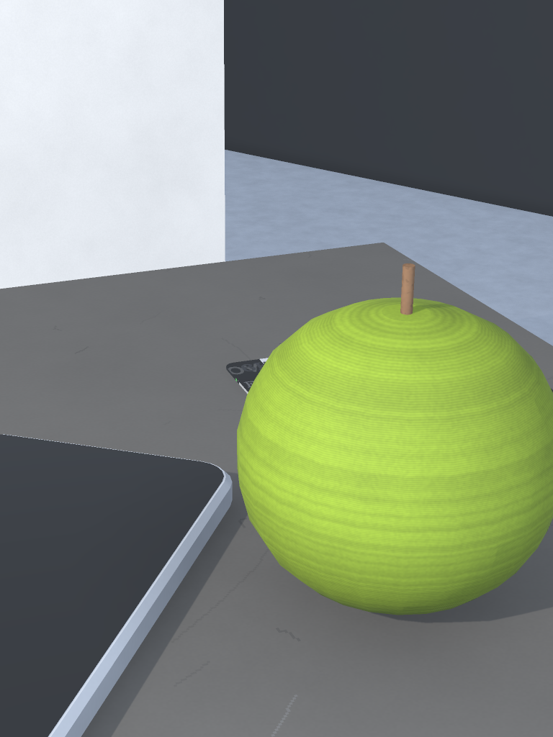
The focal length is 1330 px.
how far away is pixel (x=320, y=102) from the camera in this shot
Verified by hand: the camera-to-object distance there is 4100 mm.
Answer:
The depth is 4100 mm.
